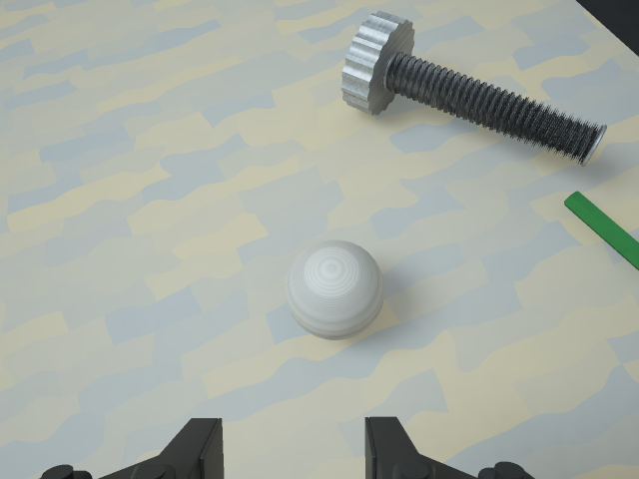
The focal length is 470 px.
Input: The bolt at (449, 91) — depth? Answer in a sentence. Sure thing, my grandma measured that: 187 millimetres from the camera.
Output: You said it's 187 millimetres.
